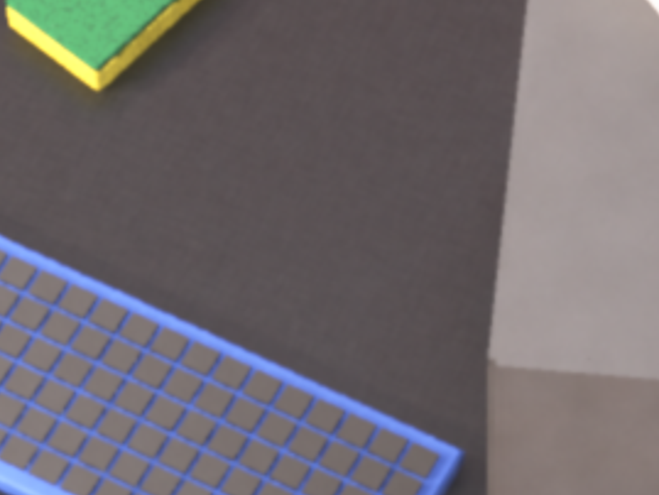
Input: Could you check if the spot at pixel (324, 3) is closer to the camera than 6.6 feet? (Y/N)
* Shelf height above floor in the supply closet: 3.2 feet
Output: N
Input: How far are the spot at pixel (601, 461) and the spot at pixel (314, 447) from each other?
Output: 1.3 feet
